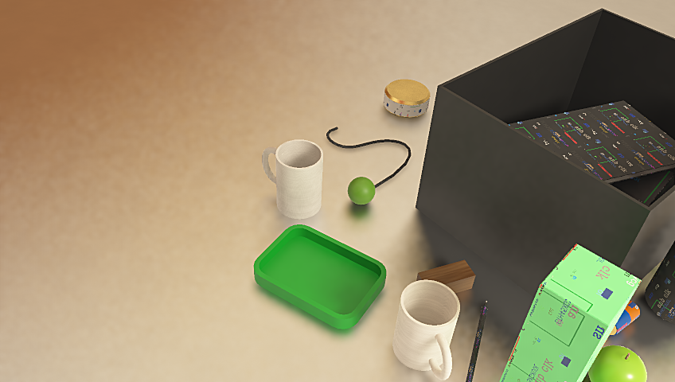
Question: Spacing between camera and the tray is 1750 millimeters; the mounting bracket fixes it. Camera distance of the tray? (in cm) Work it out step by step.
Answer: Depth = 175.0 cm, as given
Answer: 175.0 cm
